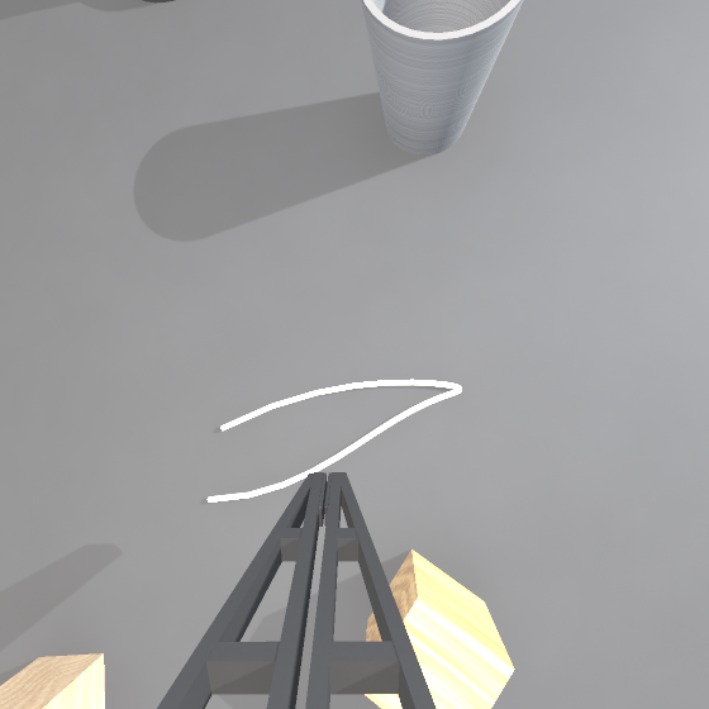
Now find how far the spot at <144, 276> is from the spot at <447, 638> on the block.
about 9.9 inches
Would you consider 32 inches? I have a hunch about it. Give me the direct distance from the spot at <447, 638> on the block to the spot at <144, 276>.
about 9.9 inches
